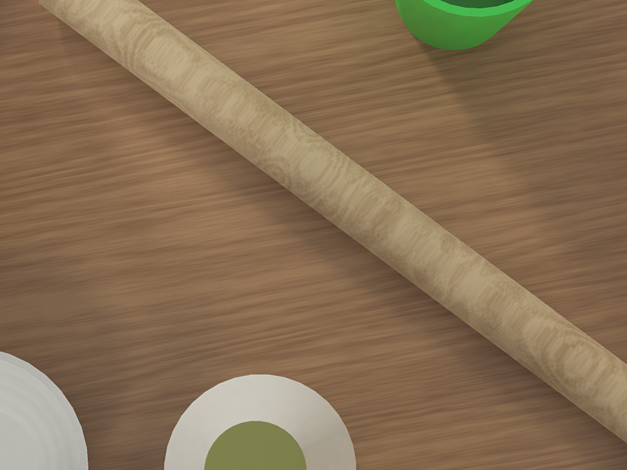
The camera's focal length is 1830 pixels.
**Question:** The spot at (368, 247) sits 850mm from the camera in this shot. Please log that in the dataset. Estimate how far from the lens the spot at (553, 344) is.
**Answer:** approx. 833mm

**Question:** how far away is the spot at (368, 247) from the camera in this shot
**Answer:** 850mm

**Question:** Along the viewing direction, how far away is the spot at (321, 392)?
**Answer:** approx. 860mm

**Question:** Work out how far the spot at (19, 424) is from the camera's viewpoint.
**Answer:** approx. 853mm

